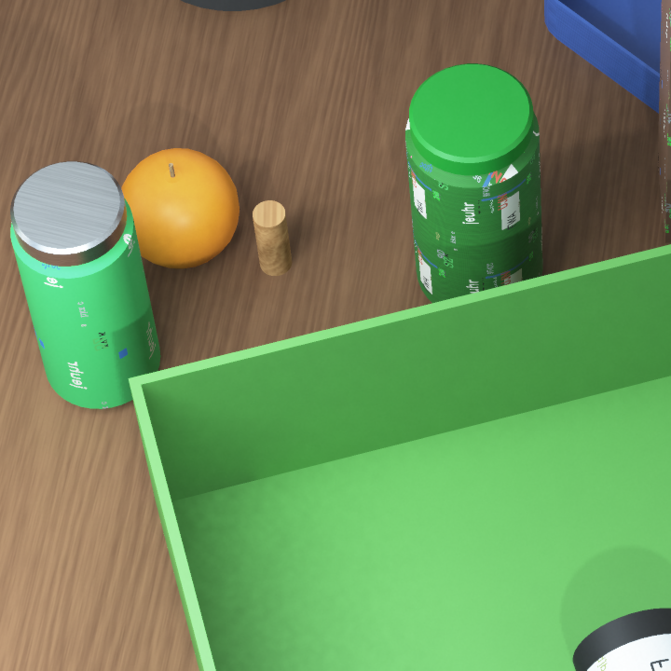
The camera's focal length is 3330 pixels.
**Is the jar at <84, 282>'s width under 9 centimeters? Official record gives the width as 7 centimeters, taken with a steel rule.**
yes

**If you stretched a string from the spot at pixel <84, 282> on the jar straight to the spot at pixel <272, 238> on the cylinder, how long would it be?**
about 17 centimeters

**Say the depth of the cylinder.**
about 207 centimeters

